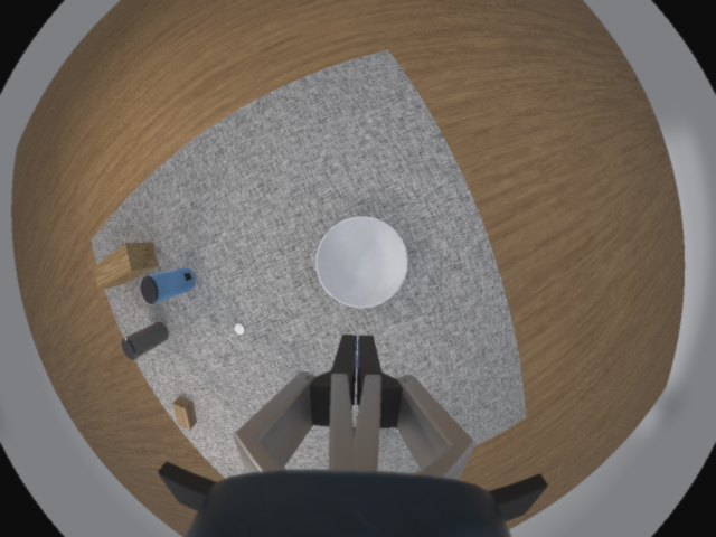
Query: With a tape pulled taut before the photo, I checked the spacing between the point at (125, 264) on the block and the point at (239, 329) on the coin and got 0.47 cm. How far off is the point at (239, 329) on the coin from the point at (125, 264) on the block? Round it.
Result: Roughly 31 cm. The 0.47 cm figure must have the wrong number or unit.
